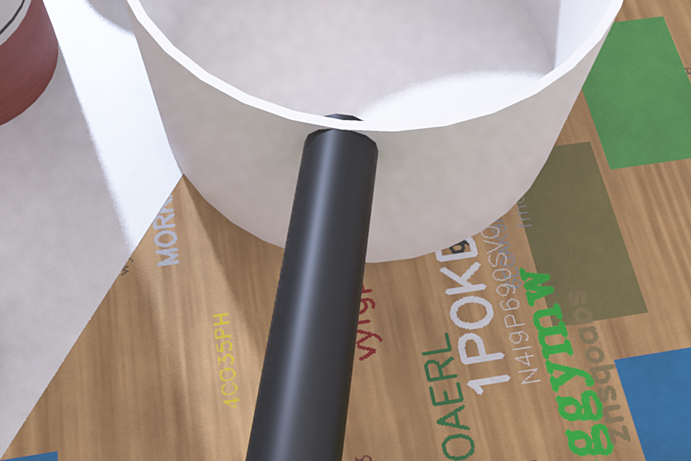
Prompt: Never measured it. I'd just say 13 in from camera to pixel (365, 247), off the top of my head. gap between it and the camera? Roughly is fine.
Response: 10 in

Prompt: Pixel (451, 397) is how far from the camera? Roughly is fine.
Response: 13 in

